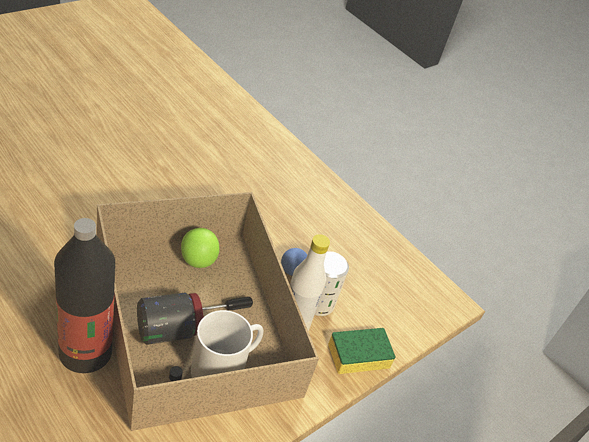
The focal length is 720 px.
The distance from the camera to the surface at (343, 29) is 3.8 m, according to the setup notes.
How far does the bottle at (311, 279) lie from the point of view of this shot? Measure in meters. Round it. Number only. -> 1.2
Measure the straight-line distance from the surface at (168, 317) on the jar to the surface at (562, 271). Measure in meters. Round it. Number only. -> 2
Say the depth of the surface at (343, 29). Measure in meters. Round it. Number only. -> 3.8
